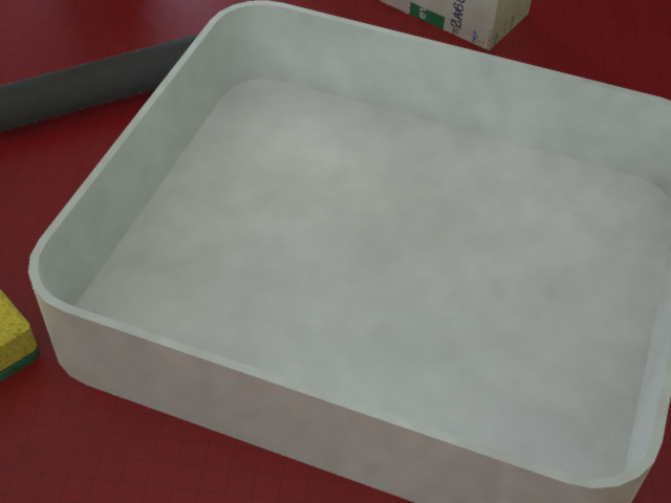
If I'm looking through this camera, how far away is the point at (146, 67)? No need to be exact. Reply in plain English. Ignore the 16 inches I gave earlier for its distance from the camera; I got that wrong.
In camera coordinates, the point at (146, 67) has a depth of 22 inches.
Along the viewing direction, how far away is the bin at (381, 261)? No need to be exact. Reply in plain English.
The camera is separated from the bin at (381, 261) by 20 inches.
